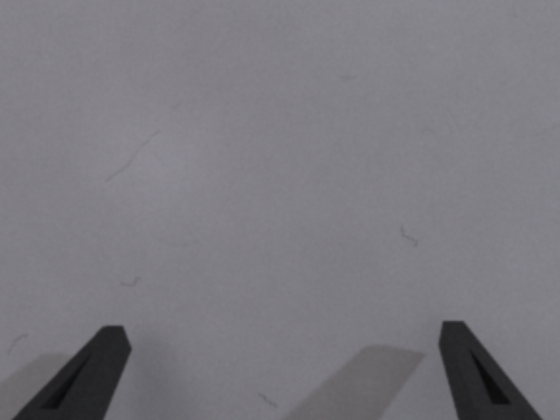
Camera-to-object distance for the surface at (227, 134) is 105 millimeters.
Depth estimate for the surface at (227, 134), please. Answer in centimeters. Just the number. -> 10.5
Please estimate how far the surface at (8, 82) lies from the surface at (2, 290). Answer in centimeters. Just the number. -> 5.3
